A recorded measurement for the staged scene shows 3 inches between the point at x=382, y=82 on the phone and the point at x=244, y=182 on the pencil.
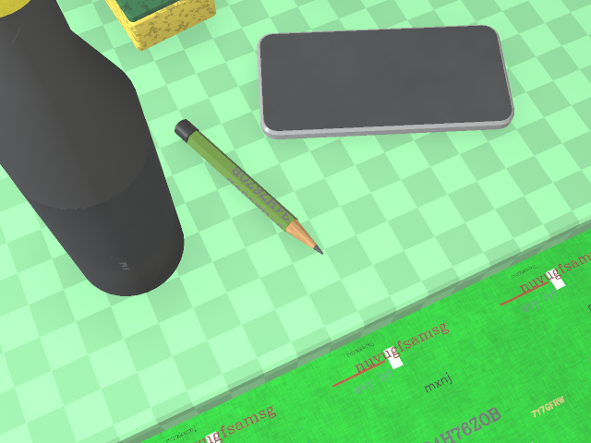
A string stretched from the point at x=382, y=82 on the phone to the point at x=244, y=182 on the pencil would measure 3 inches.
